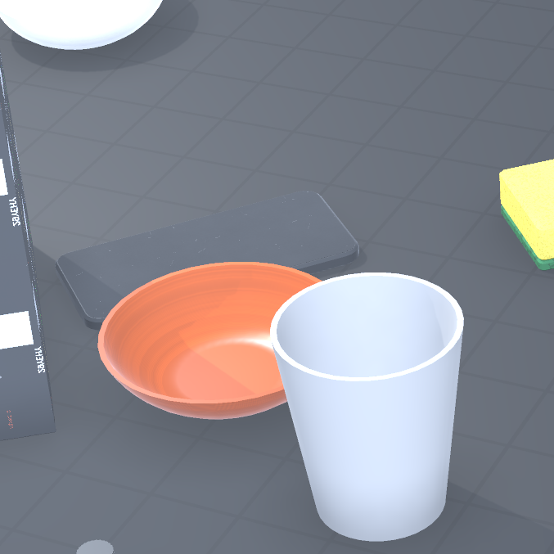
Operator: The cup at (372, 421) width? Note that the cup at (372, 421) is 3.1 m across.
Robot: Roughly 3.1 inches. The 3.1 m figure must have the wrong number or unit.
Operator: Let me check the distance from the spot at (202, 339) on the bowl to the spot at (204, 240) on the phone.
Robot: 3.7 inches
